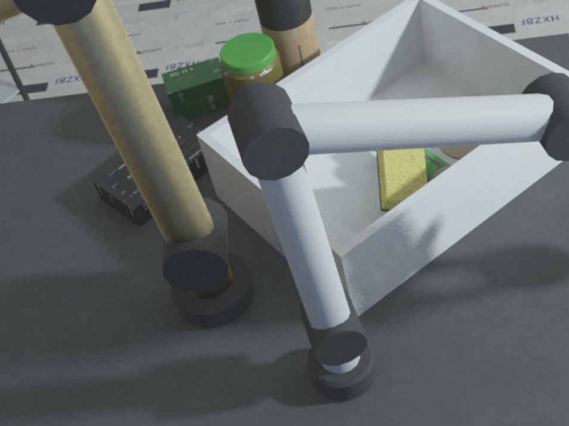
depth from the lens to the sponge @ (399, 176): 1.222 m.
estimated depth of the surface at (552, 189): 1.271 m.
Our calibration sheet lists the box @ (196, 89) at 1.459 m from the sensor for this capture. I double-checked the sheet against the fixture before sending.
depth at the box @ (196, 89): 1.459 m.
